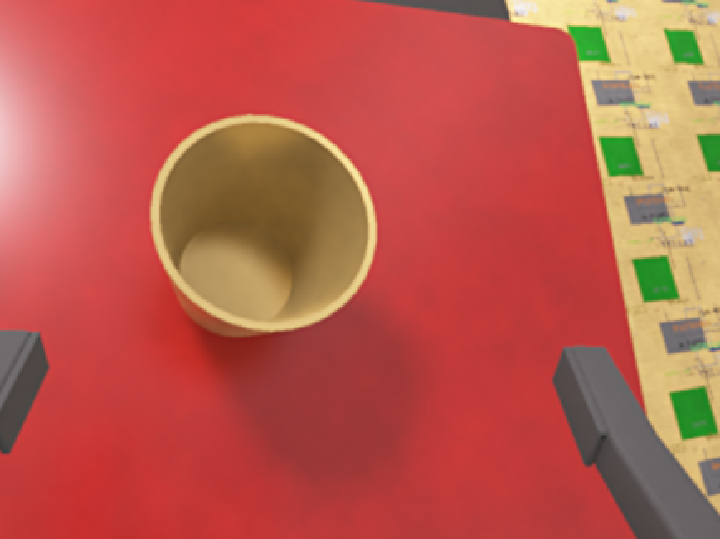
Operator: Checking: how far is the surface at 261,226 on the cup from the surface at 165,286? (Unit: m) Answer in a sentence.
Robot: The direct distance between the surface at 261,226 on the cup and the surface at 165,286 works out to 0.059 m.
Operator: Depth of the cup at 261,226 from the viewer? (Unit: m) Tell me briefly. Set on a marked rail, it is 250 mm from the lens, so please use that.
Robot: The cup at 261,226 is at a depth of 0.25 m.
